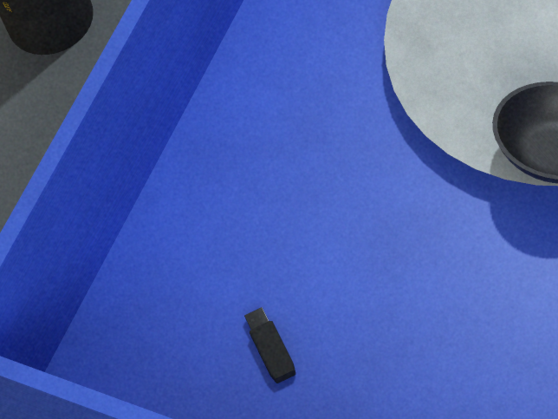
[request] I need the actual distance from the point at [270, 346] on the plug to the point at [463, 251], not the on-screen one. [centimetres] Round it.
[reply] Roughly 13 cm.
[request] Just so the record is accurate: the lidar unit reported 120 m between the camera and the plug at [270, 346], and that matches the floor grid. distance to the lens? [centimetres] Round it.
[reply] 120 m can't be right. It looks like about 120 cm.
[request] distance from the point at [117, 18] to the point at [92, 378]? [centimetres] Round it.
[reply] Roughly 27 cm.
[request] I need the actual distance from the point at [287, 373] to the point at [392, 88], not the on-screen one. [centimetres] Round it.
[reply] Roughly 21 cm.
